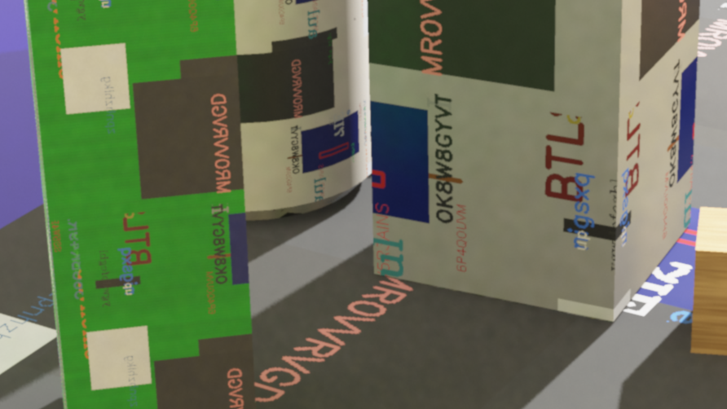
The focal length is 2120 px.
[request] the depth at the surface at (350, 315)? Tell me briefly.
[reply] The surface at (350, 315) sits about 59.6 cm away.
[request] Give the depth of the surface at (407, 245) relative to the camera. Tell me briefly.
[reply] 60.8 cm or so.
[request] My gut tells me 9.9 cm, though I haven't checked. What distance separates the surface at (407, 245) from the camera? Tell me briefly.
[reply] 60.8 cm from the camera.
